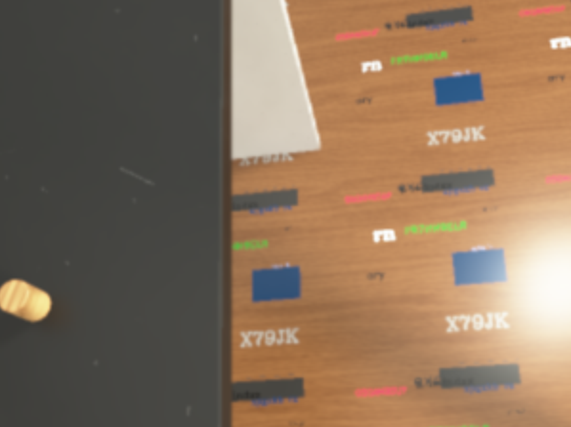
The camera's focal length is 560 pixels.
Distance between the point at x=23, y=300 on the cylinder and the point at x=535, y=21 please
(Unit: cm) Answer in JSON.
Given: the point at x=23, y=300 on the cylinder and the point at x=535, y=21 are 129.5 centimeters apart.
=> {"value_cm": 129.5}
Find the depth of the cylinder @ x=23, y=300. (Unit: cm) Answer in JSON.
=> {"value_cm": 49.1}
